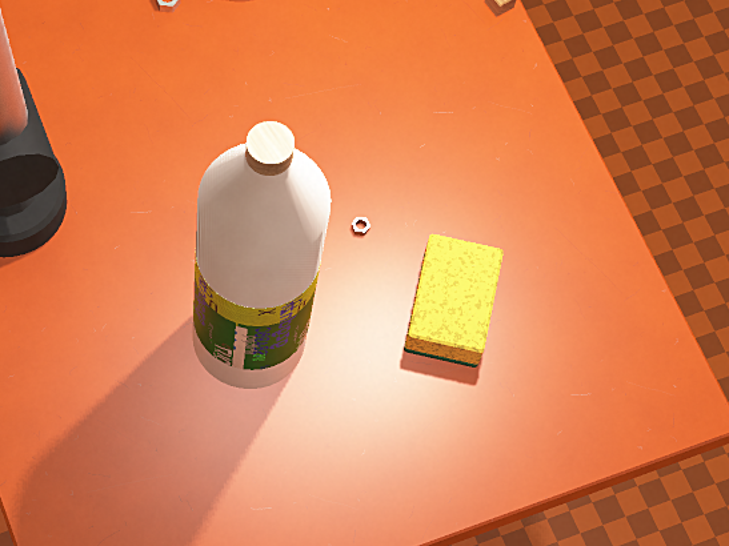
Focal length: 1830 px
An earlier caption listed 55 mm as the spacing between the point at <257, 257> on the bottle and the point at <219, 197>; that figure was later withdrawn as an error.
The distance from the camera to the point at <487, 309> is 1409 mm.
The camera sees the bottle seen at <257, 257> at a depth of 1186 mm.
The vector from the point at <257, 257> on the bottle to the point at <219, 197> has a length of 46 mm.
